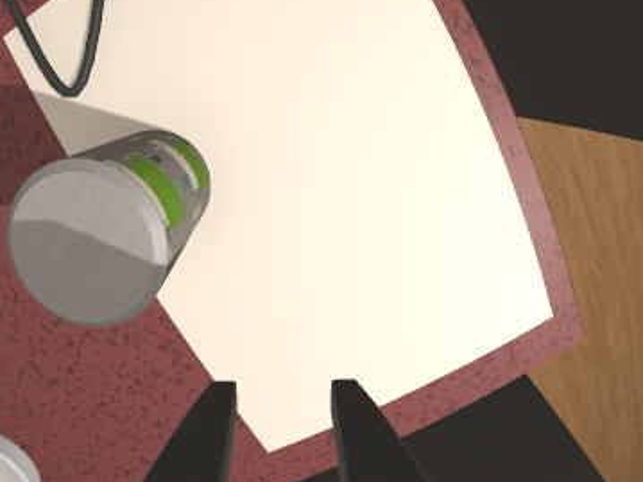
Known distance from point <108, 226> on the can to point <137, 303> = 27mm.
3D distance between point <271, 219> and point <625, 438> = 1661mm.
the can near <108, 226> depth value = 138mm.
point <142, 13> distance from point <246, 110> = 75mm.
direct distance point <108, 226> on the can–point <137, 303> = 27mm.
